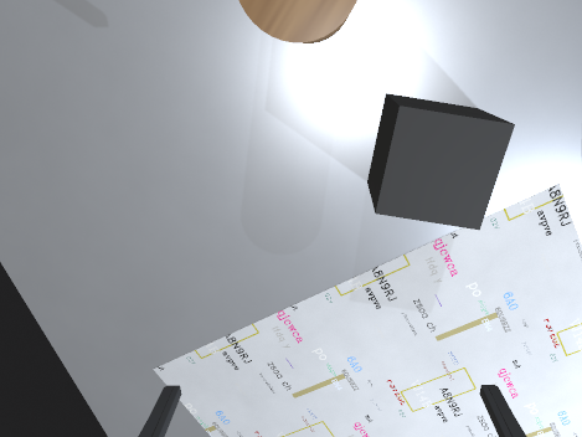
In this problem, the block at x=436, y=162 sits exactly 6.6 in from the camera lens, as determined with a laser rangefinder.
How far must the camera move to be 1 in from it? 5.6 in
